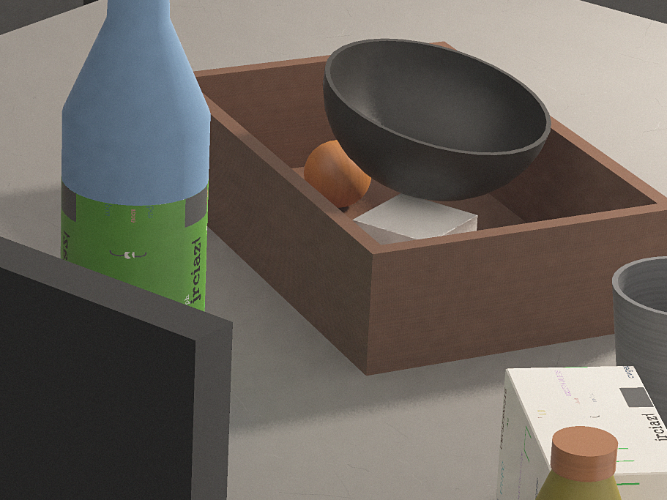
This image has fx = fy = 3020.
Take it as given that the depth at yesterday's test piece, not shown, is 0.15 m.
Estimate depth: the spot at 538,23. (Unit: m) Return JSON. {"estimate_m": 2.27}
